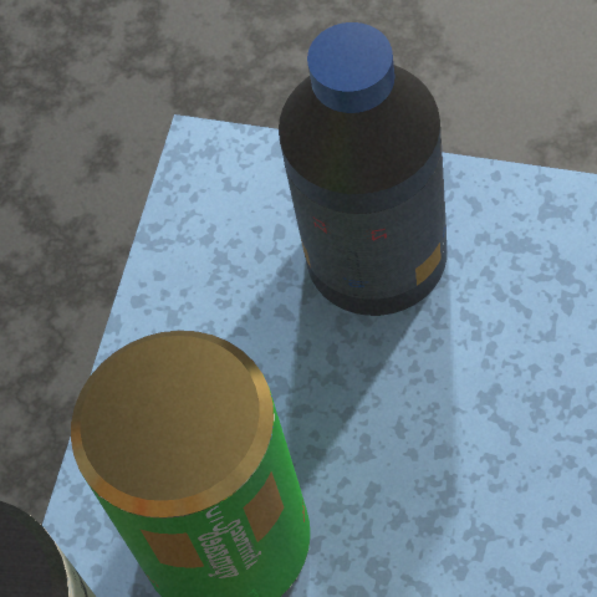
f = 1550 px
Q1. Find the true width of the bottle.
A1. Just about 5.8 cm.

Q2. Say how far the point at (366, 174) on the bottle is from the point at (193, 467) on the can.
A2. Straight line: 13.2 cm.

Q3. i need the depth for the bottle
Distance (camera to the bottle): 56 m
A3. That 56 m doesn't fit this picture. I'd estimate 56.5 cm.

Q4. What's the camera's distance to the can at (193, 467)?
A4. It's about 49.3 cm away.

